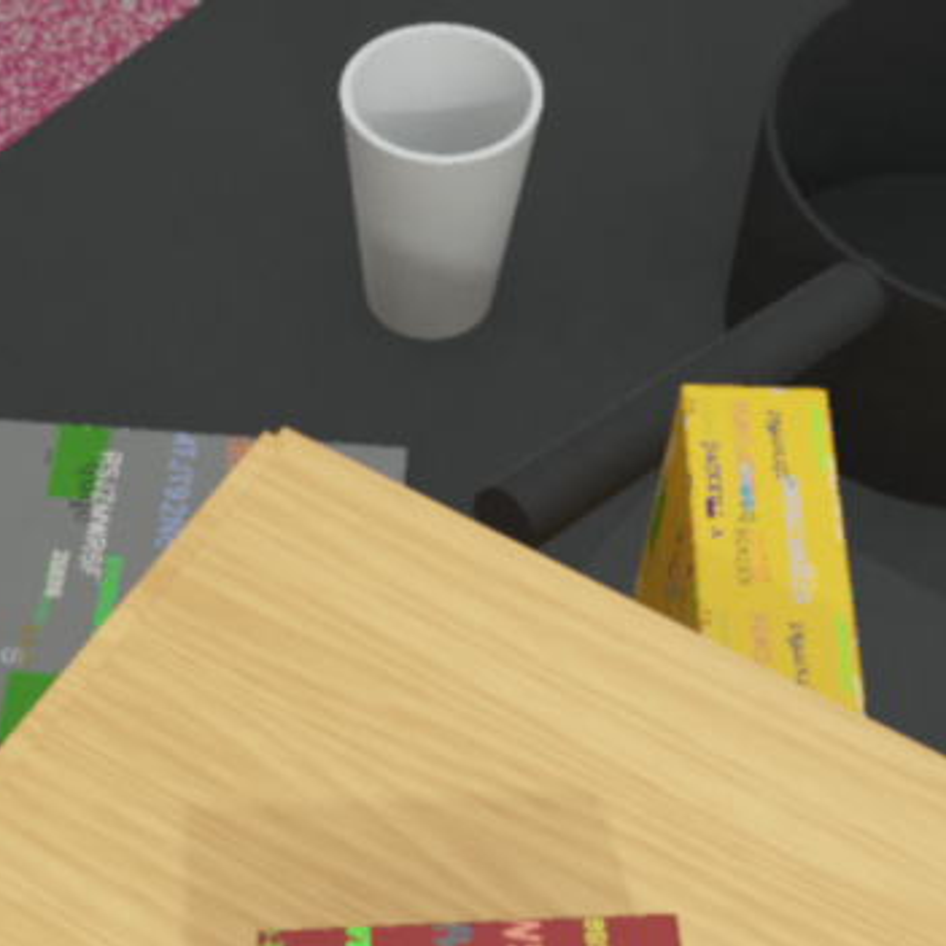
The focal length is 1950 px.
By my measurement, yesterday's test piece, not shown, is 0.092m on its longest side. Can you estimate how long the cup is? Approximately 0.106m
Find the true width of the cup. Approximately 0.059m
